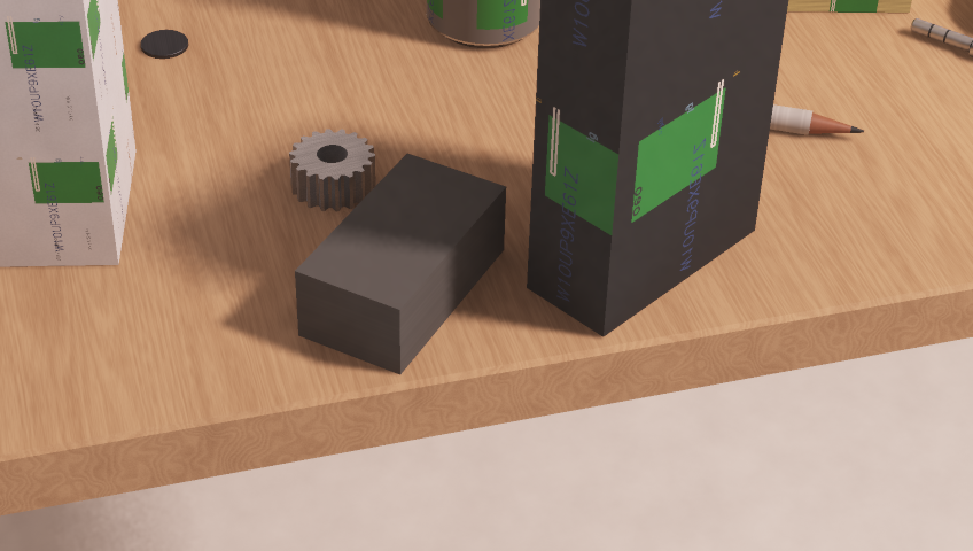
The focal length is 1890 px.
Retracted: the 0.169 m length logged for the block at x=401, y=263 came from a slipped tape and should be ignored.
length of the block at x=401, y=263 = 0.088 m
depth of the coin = 0.834 m
